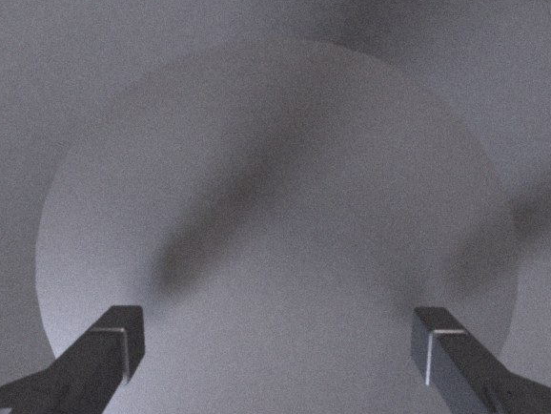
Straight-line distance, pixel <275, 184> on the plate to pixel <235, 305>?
around 3.9 centimetres
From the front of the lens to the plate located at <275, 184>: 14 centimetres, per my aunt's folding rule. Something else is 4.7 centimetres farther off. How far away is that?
18.7 centimetres
